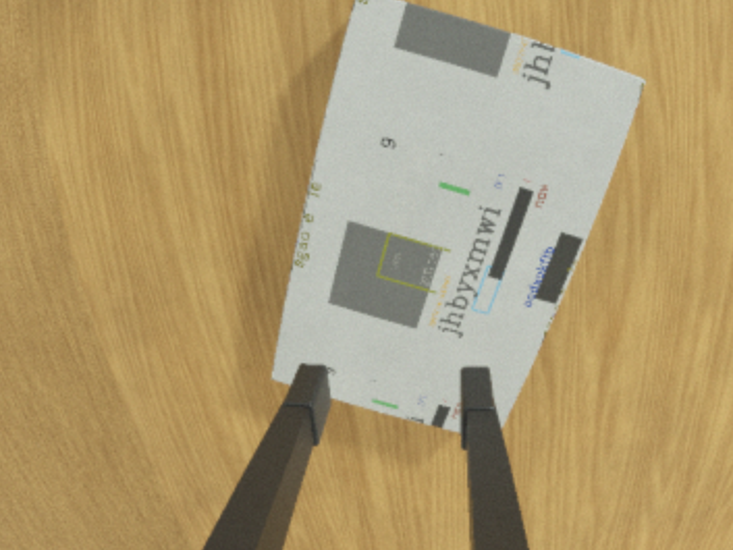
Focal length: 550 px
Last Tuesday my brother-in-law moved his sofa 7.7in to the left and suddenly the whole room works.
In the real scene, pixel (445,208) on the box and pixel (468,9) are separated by 4in, point to point.
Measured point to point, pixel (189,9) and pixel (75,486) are 82in apart.
